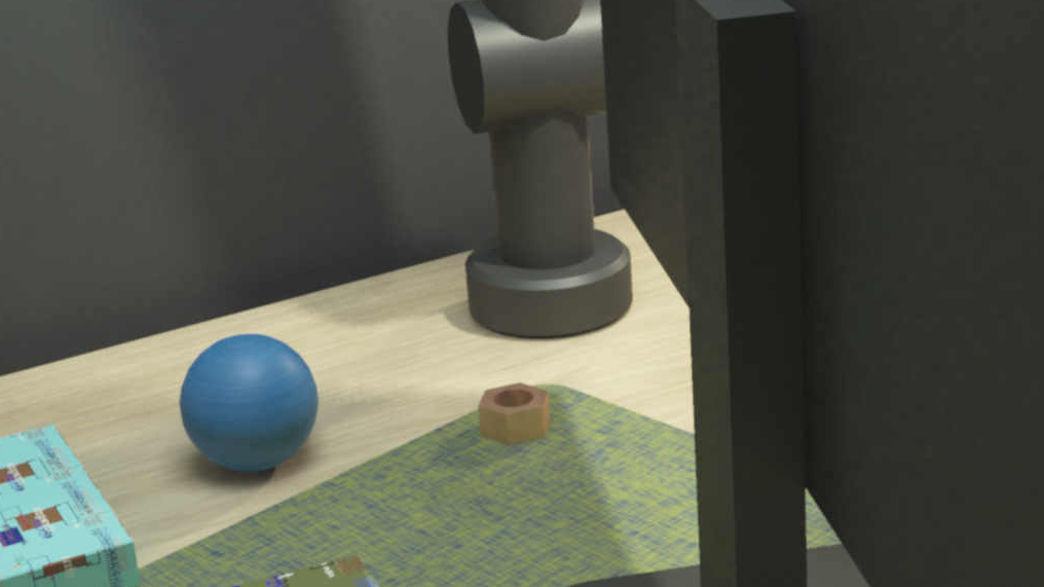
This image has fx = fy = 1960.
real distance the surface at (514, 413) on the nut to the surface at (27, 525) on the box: 9.3 inches.
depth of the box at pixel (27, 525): 34.3 inches.
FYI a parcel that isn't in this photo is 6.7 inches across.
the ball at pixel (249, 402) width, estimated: 2.6 inches.
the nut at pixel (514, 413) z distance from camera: 37.7 inches.
